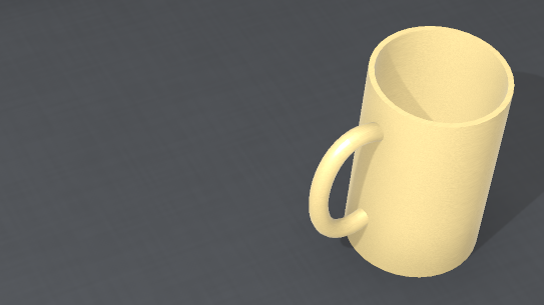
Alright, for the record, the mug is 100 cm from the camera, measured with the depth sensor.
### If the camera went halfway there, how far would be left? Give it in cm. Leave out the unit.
50

